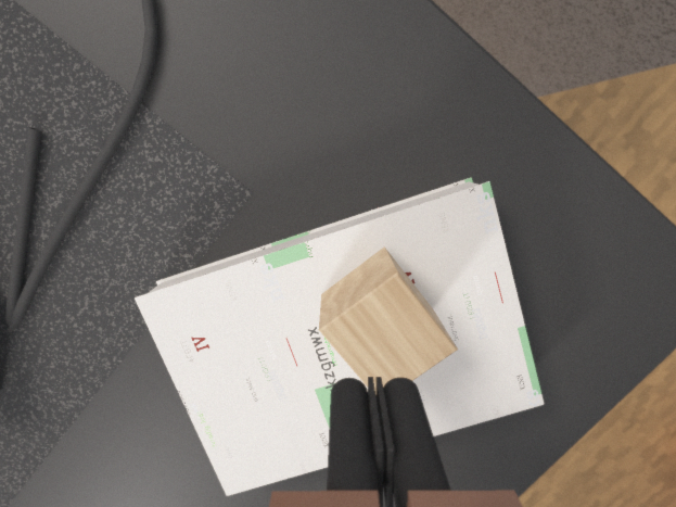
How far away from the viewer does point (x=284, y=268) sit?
~202 mm.
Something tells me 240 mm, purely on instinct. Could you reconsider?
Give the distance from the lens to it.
~202 mm.
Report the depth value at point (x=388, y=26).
~204 mm.
